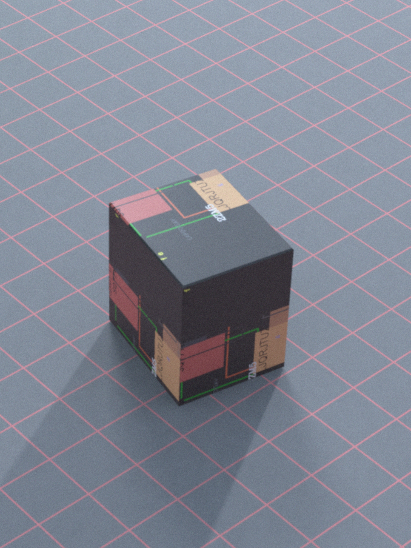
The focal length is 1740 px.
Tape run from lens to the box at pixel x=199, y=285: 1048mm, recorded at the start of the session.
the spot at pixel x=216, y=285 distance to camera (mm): 1056
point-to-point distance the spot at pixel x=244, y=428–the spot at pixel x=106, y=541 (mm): 126
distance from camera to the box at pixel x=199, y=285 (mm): 1048
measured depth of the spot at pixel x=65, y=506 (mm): 1037
